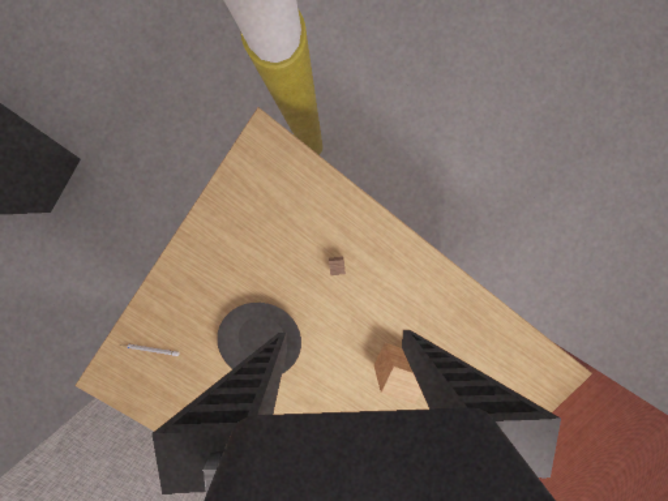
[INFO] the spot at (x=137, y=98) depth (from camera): 108 centimeters
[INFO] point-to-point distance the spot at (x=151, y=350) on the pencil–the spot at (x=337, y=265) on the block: 36 centimeters
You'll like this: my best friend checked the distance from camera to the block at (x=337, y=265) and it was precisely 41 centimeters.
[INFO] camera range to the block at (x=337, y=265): 41 centimeters
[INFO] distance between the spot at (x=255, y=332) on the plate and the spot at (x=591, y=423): 59 centimeters
